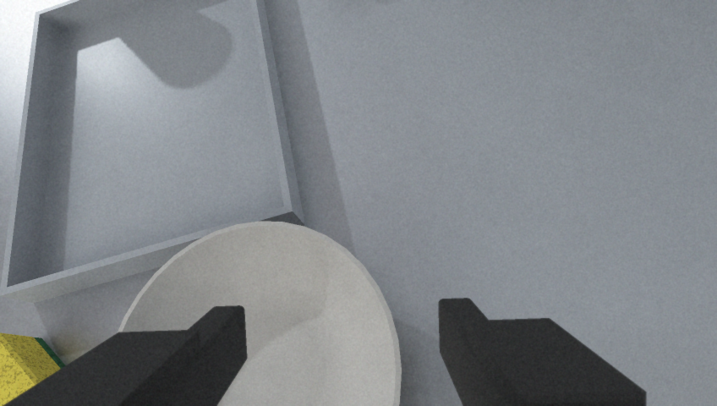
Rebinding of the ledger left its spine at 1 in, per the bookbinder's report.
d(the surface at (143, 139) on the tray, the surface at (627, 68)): 14.8 in
